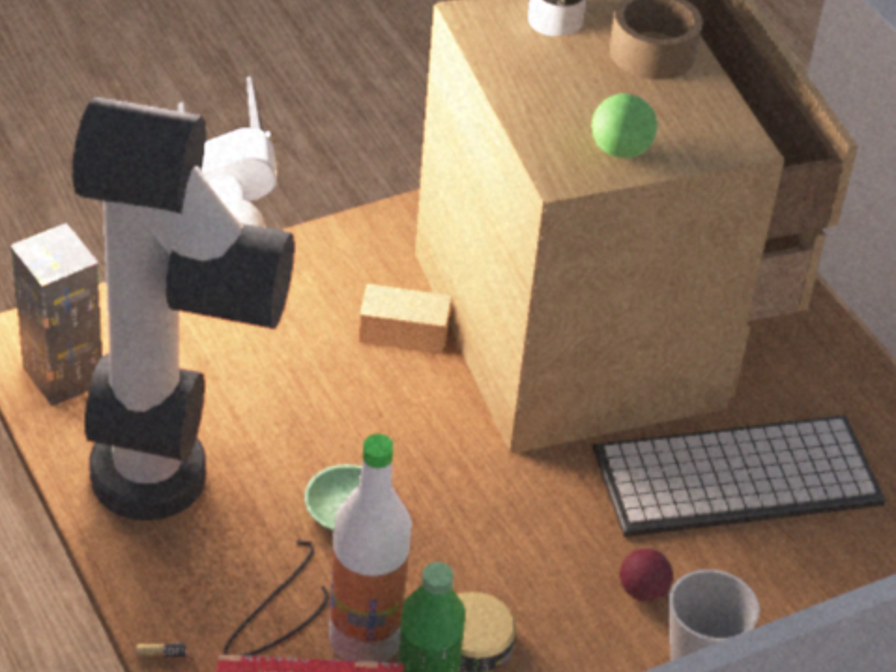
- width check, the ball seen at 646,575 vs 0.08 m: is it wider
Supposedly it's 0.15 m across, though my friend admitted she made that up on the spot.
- no
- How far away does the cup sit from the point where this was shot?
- 2.32 m
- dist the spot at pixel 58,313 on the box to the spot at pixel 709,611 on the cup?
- 0.78 m
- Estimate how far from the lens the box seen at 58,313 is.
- 2.47 m
